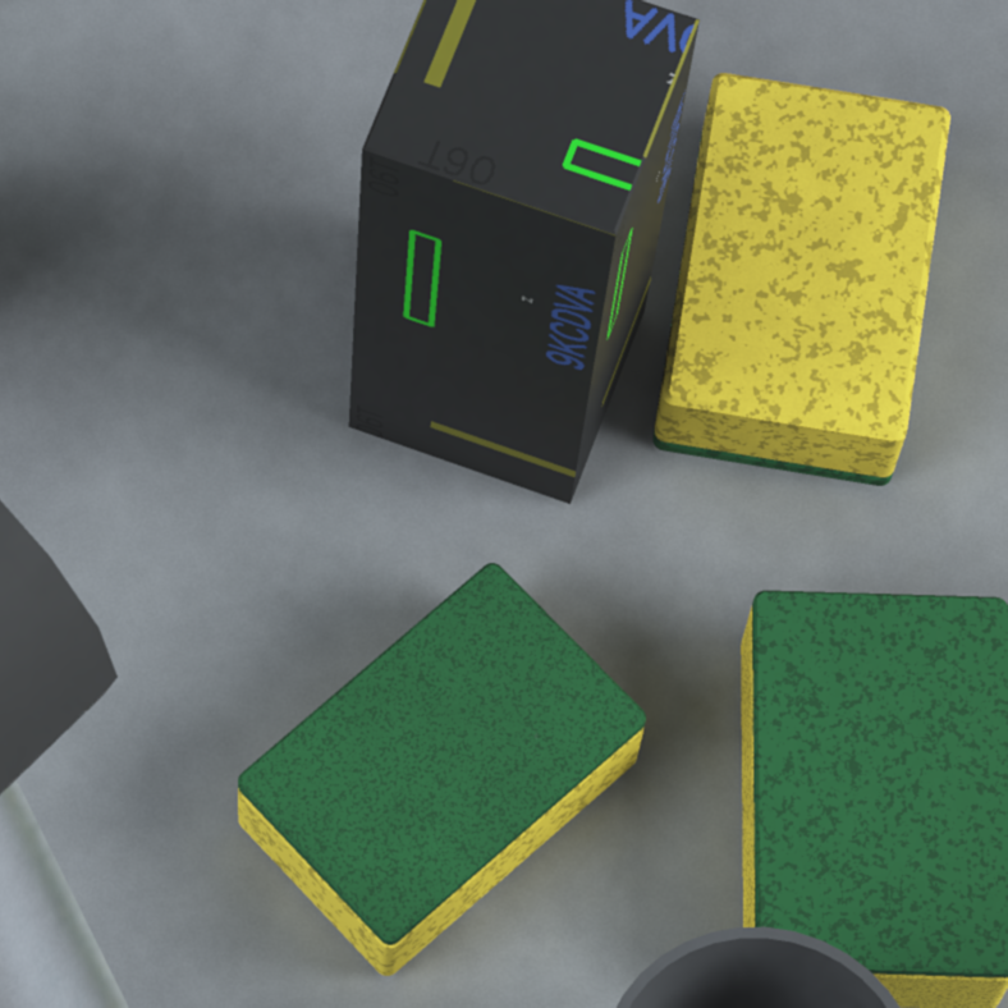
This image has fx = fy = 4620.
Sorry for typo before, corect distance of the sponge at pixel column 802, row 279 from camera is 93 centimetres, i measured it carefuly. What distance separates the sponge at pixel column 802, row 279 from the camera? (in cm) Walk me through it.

Depth ~ 93.0 cm, as given
No estimate is needed, so the answer is 93.0 cm.
